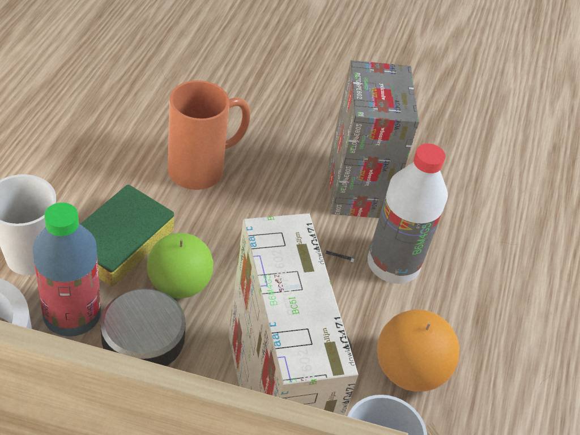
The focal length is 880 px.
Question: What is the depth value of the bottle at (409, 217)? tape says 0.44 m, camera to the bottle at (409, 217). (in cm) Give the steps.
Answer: Distance = 44.0 cm, as given
There's nothing to calculate: the depth is 44.0 cm.
